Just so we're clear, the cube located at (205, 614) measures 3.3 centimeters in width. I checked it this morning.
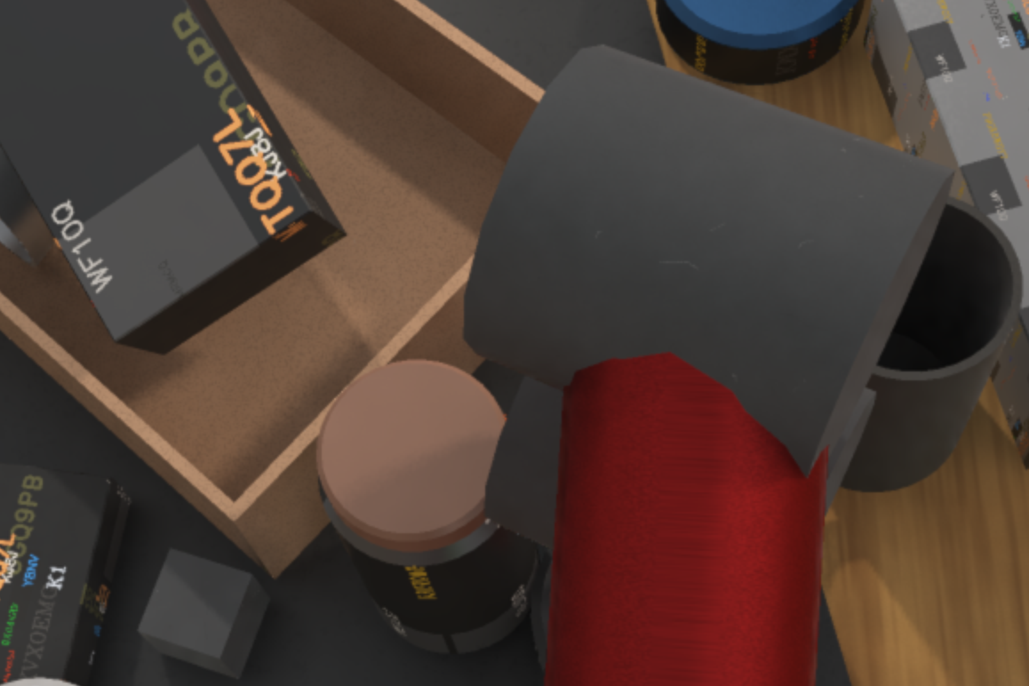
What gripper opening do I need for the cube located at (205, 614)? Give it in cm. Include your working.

True size ≈ 3.3 cm (given)
Answer: 3.3 cm
